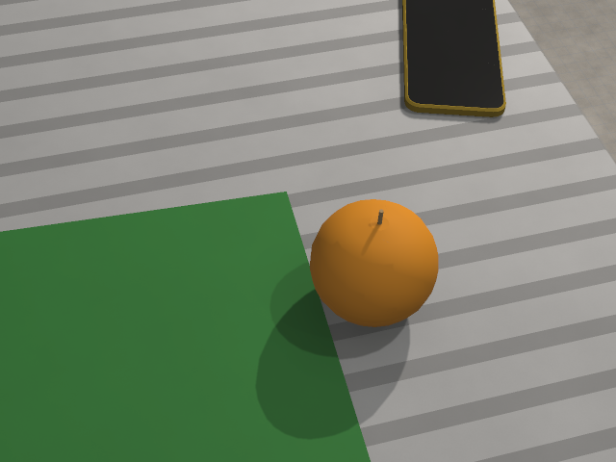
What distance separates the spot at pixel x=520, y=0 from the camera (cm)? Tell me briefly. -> Measured from the camera, the spot at pixel x=520, y=0 is 196.1 cm away.
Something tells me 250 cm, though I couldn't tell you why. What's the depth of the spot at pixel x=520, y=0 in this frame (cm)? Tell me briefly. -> The camera sees the spot at pixel x=520, y=0 at a depth of 196.1 cm.
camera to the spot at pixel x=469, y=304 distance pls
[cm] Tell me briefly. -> The z-distance from the camera to the spot at pixel x=469, y=304 is 69.9 cm.
